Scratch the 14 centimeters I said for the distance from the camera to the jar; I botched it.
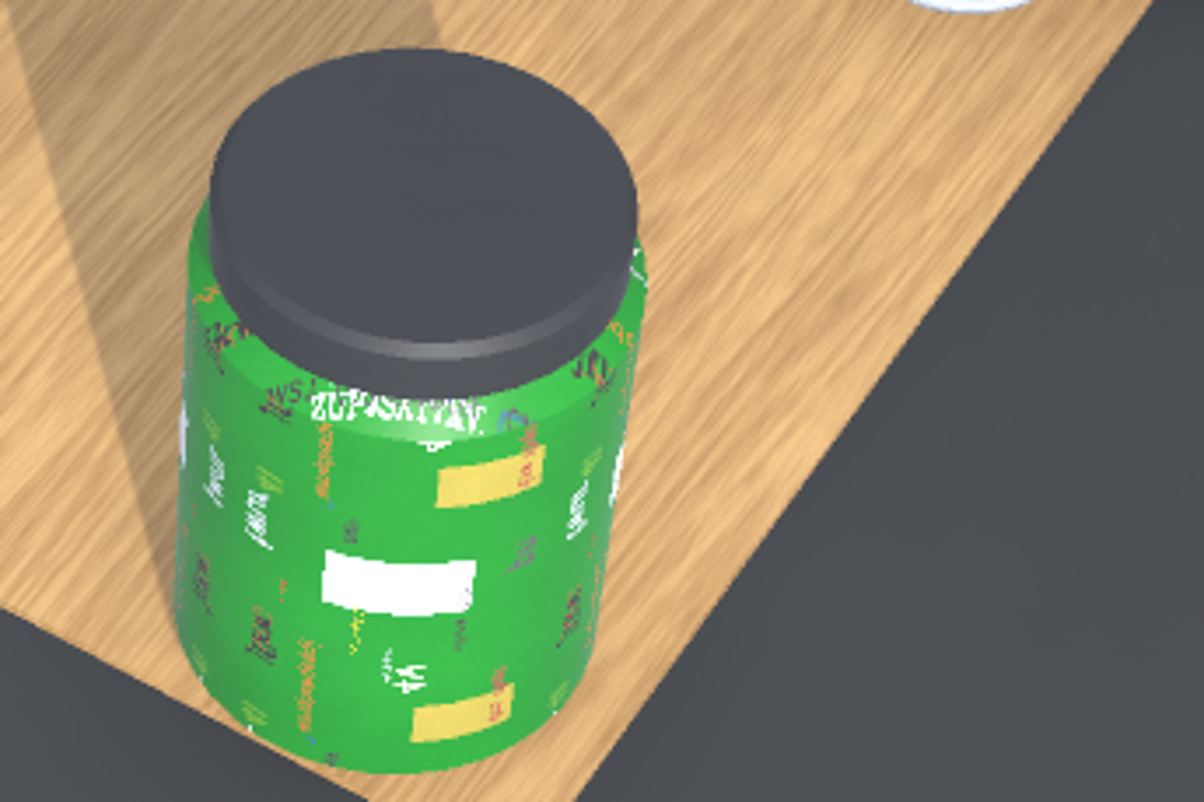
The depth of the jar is 82 centimeters.
